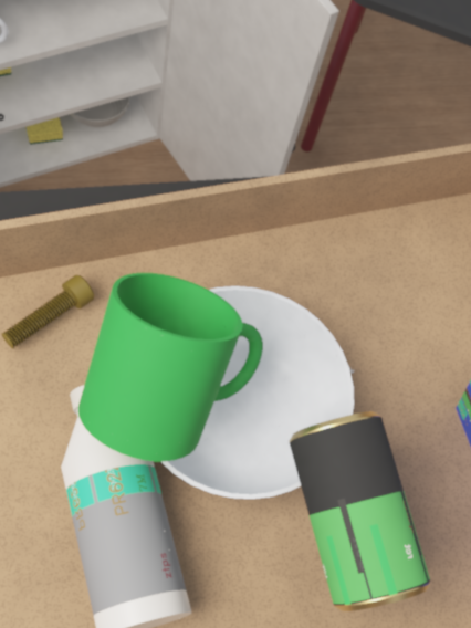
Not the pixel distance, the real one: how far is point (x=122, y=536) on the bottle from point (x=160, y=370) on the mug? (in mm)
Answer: 124
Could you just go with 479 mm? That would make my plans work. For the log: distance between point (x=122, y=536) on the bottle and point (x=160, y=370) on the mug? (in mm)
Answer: 124
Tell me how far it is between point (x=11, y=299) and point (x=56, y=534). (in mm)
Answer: 197
